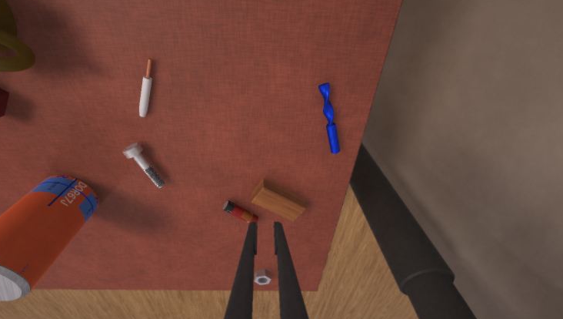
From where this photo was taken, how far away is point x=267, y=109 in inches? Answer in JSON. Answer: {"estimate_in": 9.8}
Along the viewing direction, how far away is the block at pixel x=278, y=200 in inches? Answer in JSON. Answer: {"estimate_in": 11.5}
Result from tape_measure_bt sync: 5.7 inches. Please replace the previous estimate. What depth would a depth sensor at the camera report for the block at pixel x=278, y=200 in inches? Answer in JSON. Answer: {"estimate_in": 5.7}
